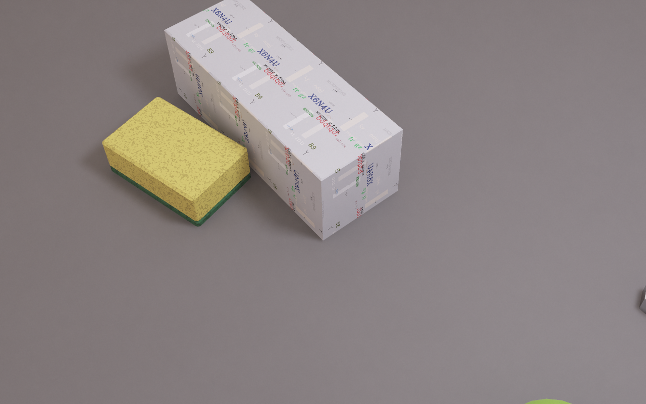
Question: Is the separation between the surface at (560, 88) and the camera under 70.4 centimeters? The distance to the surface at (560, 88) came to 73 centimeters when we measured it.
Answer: no

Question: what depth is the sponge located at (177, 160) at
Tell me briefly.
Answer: 63.8 centimeters.

